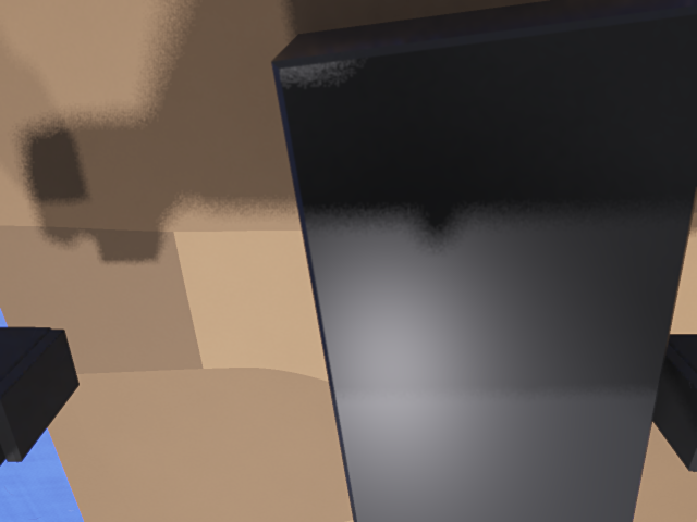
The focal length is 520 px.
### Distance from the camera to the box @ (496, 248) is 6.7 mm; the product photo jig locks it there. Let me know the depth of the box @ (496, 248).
It looks closer to 6.7 centimeters, so I'd double-check that 6.7 mm.

